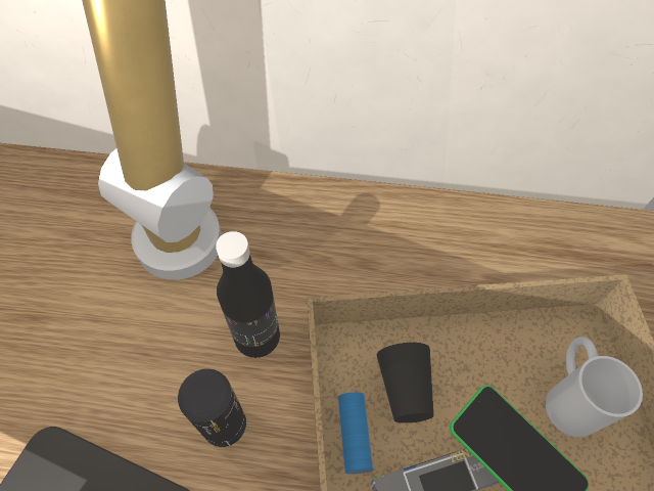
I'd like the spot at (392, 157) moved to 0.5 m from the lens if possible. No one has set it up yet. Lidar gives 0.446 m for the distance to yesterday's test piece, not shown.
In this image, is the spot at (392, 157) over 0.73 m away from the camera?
yes

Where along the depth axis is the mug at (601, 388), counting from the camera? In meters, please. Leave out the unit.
0.638

